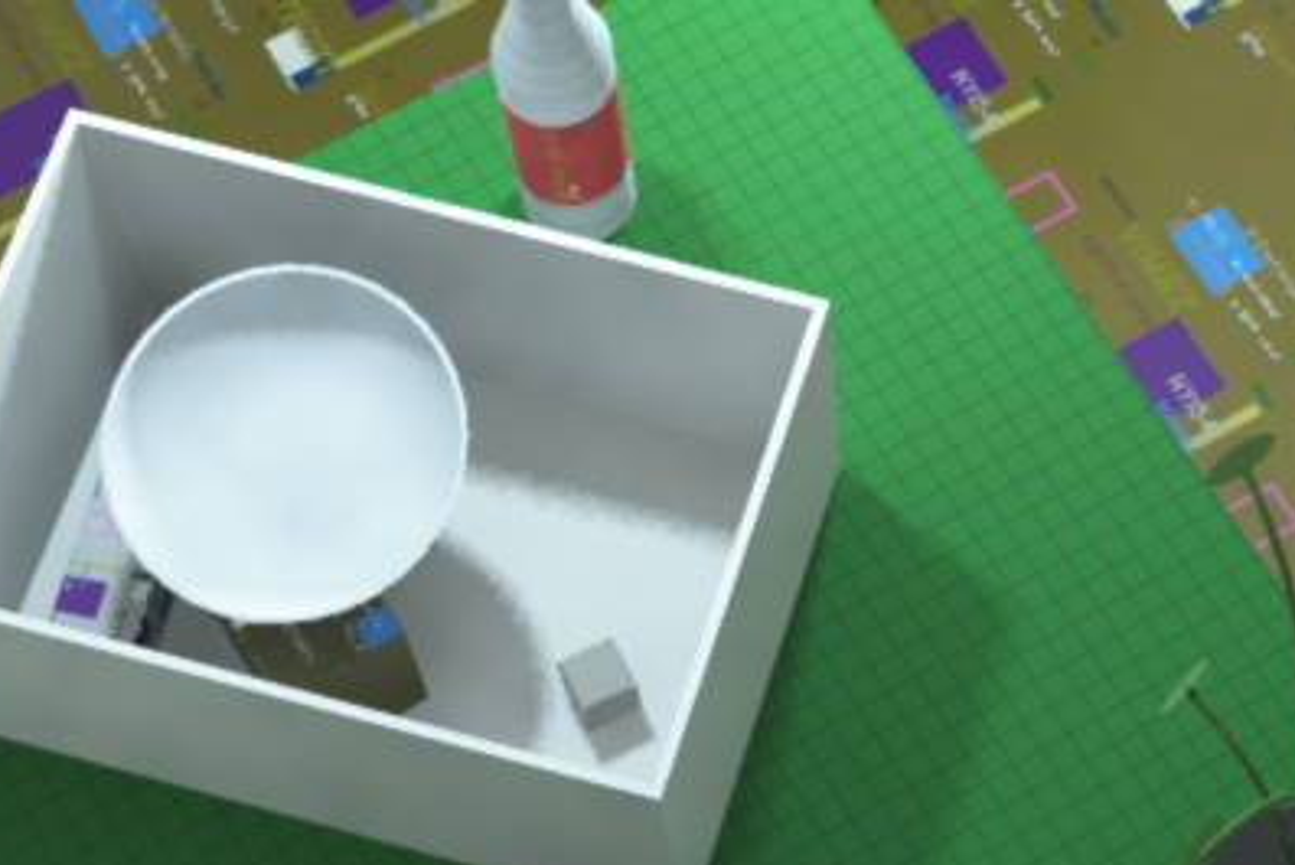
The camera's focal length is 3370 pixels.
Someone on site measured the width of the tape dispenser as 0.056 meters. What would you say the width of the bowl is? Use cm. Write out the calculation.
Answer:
Distance ≈ 160.4 cm
Edges: (102, 443), (464, 443)
Span in pixels = 464 - 102 = 362 px
True span = distance · span in pixels / focal length = 160.4 · 362 / 3370 = 17.2 cm
